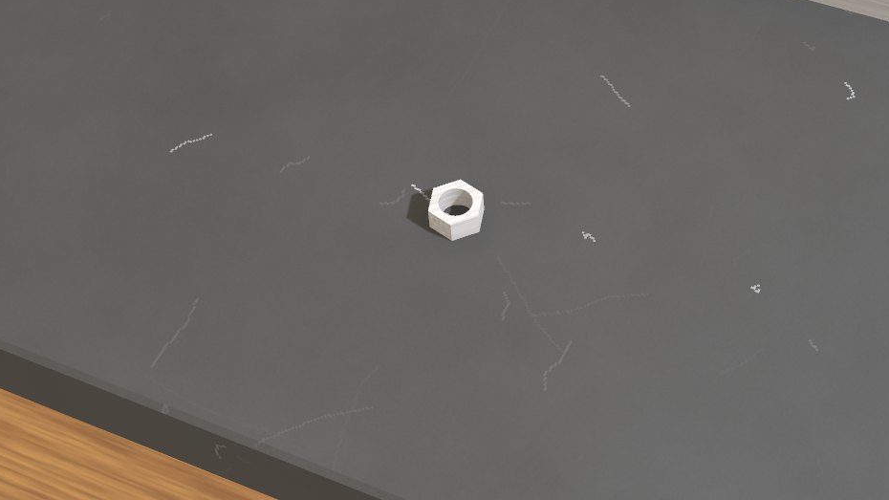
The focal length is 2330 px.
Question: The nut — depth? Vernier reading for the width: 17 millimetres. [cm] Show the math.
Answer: Real span ≈ 1.7 cm (from the question)
Edges: (429, 204), (481, 215)
Apparent span = √((481 − 429)² + (215 − 204)²) = 53 px
Distance = focal length × real span ÷ apparent span = 2330 × 1.7 ÷ 53 = 74.7 cm
